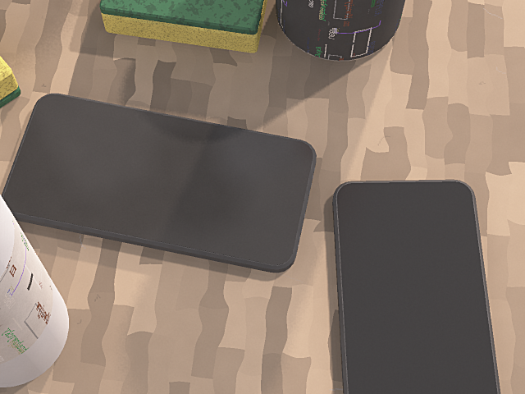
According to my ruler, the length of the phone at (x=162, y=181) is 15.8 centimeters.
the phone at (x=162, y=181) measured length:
15.8 centimeters.
